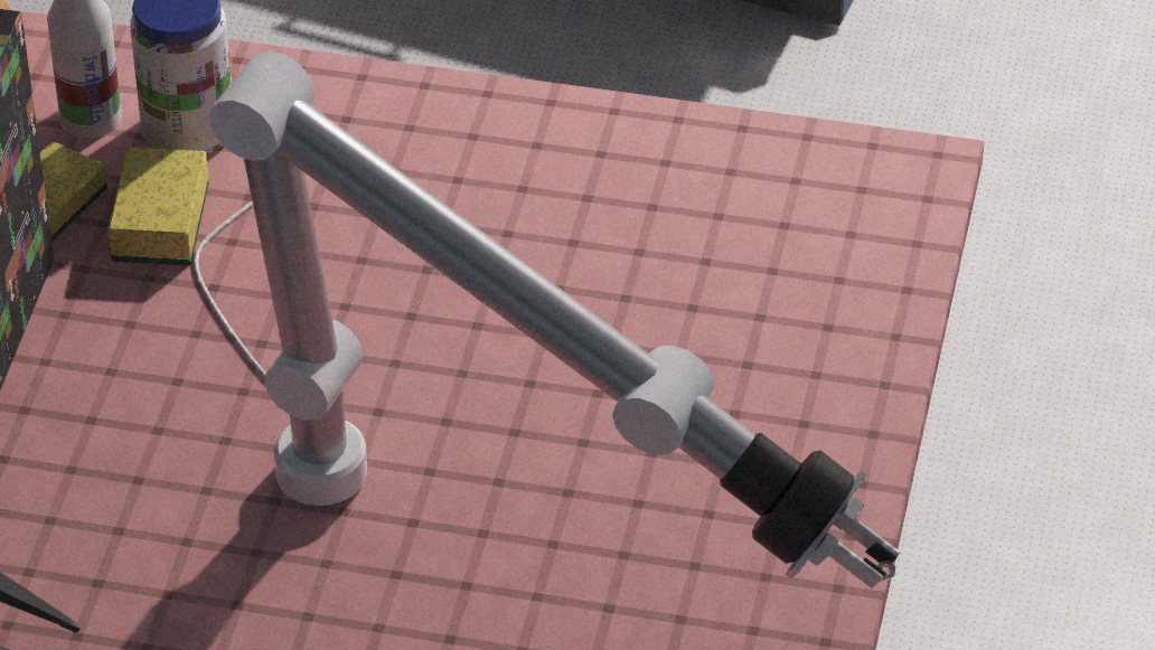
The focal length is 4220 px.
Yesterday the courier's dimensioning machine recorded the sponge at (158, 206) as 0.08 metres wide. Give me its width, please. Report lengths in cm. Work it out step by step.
Real span = 8.0 cm (given)
There's nothing to calculate: the width is 8.0 cm.
